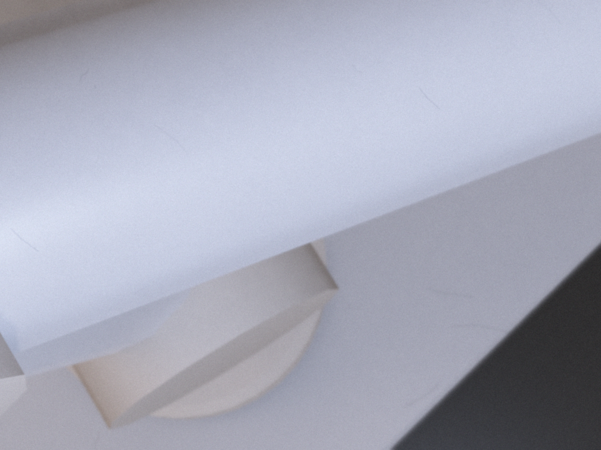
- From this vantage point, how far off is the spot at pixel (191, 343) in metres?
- 0.403m
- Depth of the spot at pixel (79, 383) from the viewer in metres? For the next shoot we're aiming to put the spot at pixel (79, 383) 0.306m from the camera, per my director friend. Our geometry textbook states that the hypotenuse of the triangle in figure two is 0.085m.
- 0.55m
